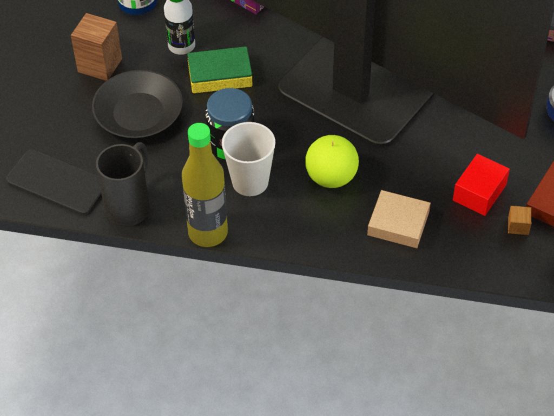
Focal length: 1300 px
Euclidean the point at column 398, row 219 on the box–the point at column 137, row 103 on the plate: 0.48 m.
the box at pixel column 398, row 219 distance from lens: 1.94 m.
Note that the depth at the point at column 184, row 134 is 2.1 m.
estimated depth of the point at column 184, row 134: 2.1 m.
